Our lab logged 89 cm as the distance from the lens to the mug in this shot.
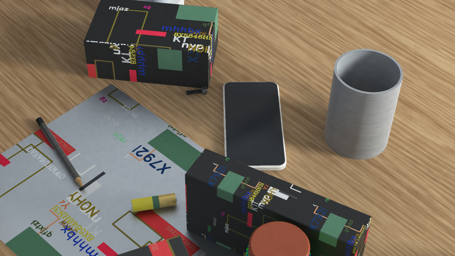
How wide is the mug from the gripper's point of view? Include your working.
Distance from the camera ≈ 89.0 cm, as given
Edge pixels: (329, 96), (394, 112)
Size in the image = √((394 − 329)² + (112 − 96)²) = 67 px
Focal length ≈ 770 px
Actual size = distance from the camera × size in the image / focal length = 89.0 × 67 / 770 = 7.7 cm
